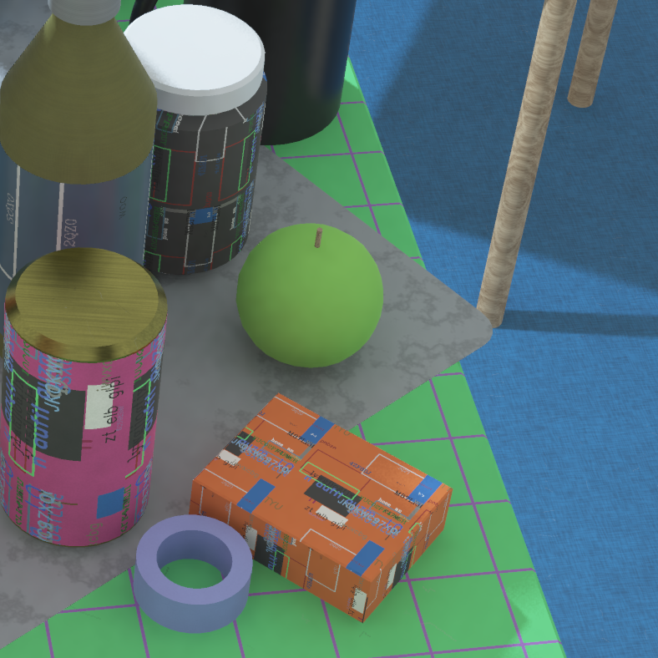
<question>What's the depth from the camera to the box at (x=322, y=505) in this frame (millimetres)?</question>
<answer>1065 millimeters</answer>
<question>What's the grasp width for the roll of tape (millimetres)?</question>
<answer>48 millimeters</answer>
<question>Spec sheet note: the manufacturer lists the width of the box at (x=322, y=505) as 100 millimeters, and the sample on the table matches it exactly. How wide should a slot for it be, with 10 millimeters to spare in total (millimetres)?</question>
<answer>110 millimeters</answer>
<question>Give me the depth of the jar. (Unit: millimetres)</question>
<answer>1192 millimeters</answer>
